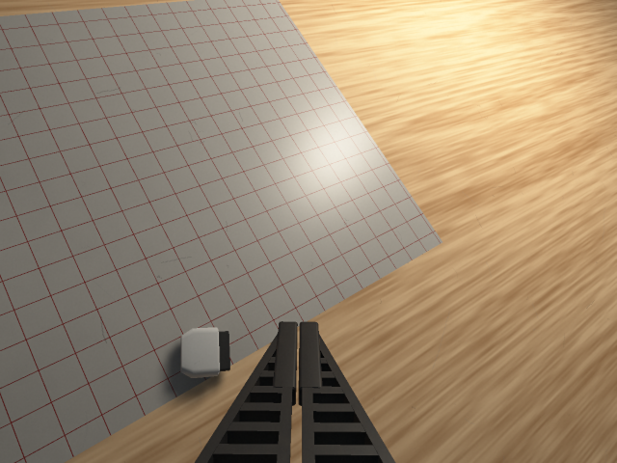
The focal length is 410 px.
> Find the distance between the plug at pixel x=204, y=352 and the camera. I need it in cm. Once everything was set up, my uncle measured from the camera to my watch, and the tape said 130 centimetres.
23
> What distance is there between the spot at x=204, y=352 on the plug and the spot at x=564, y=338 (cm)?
30
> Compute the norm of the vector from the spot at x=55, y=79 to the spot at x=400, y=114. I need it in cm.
29
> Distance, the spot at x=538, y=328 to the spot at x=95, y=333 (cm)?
33
